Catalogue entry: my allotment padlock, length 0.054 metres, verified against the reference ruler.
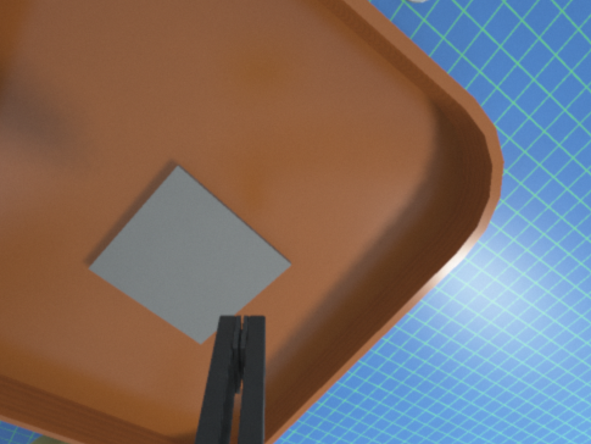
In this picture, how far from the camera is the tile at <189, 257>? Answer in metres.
about 0.192 metres
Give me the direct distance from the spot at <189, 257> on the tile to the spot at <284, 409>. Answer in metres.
about 0.131 metres
